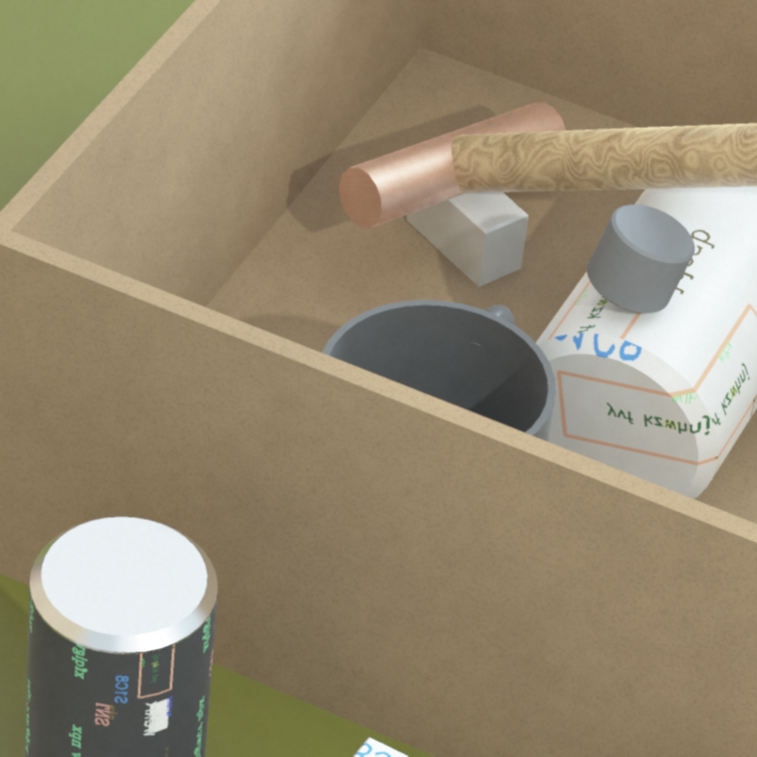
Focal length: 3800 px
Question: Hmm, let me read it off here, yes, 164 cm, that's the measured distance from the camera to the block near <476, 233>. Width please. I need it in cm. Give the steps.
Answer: Distance from the camera ≈ 164.0 cm (from the question)
Opposite edges: (448, 200), (521, 267)
Size in pixels = √((521 - 448)² + (267 - 200)²) = 99 px
Real size = distance from the camera × size in pixels / focal length = 164.0 × 99 / 3800 = 4.3 cm
